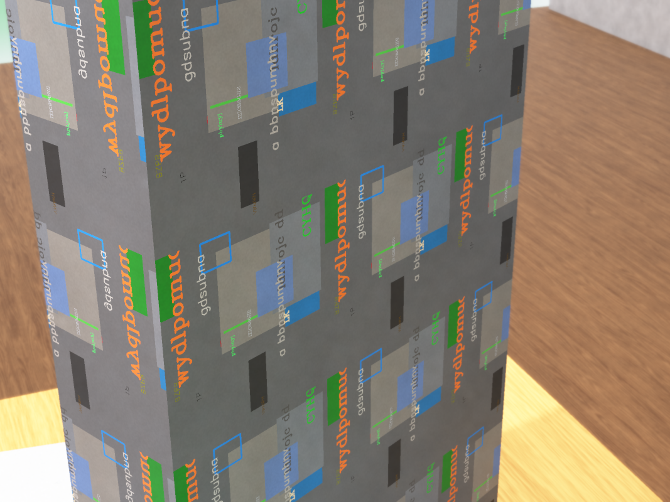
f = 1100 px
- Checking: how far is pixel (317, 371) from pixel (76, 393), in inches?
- 3.1 in
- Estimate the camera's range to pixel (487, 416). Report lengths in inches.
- 18.8 in
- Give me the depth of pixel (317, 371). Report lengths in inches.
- 14.7 in
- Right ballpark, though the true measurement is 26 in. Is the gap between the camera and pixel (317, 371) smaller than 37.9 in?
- Yes
